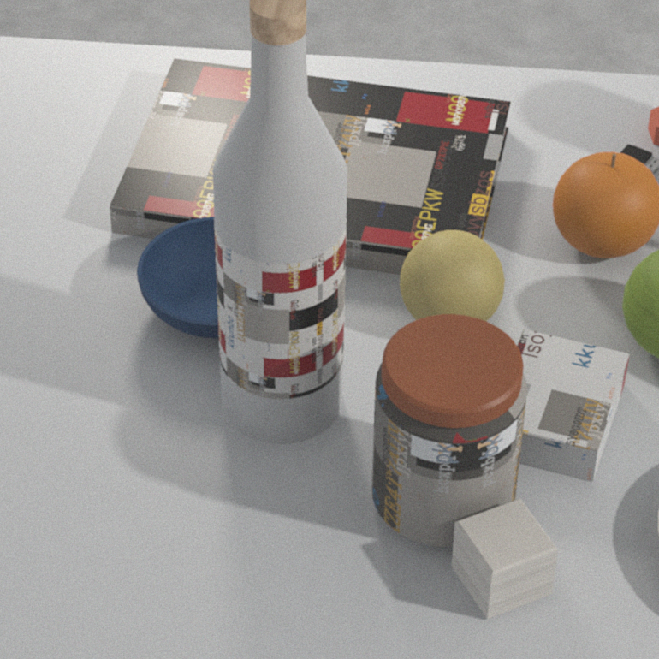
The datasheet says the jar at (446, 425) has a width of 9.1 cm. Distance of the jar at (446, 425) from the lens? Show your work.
Actual size = 9.1 cm (from the question)
Edge pixels: (374, 427), (522, 433)
Apparent size = √((522 - 374)² + (433 - 427)²) = 148 px
Focal length ≈ 2010 px
Distance from the camera = focal length × actual size / apparent size = 2010 × 9.1 / 148 = 123.6 cm
